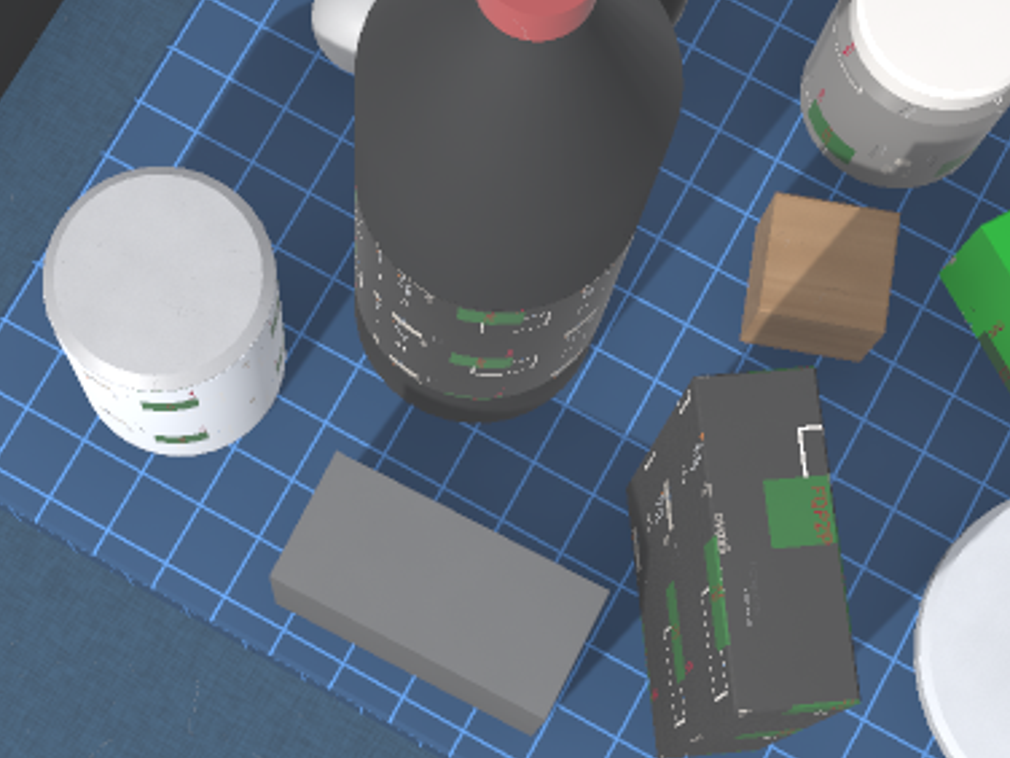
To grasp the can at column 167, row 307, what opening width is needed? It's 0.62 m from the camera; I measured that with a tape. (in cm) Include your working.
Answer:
Distance from the camera ~ 62.0 cm (your figure)
Opposite edges: (71, 359), (273, 258)
Size in the image = sqrt((273 - 71)**2 + (359 - 258)**2) = 226 px
Focal length ~ 2340 px
Real size = distance from the camera * size in the image / focal length = 62.0 * 226 / 2340 = 6.0 cm
